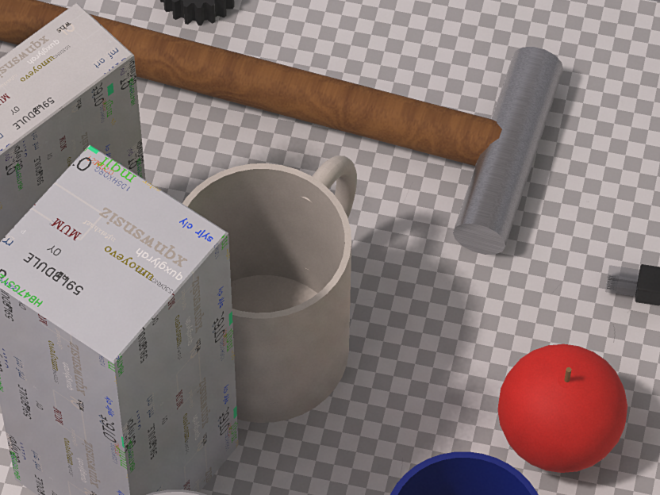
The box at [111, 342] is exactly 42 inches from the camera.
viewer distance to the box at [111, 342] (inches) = 42
